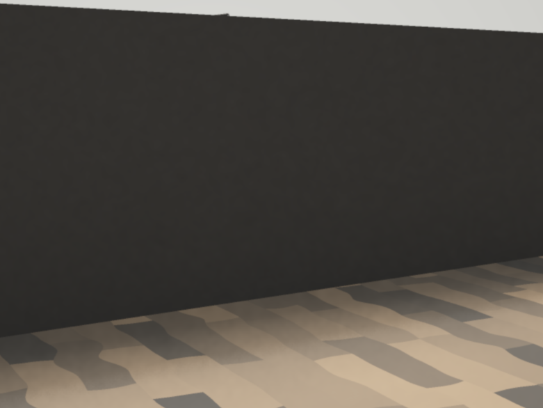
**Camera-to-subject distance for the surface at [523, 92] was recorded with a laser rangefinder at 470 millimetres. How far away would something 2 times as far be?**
940 millimetres

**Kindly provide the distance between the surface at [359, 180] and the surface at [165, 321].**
~120 millimetres

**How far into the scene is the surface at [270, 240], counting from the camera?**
~384 millimetres

